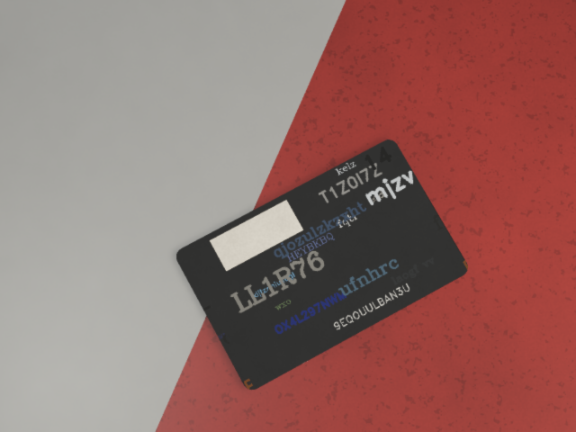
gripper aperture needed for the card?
54 millimetres
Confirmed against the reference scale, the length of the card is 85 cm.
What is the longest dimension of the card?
Roughly 85 millimetres. The 85 cm figure must have the wrong number or unit.
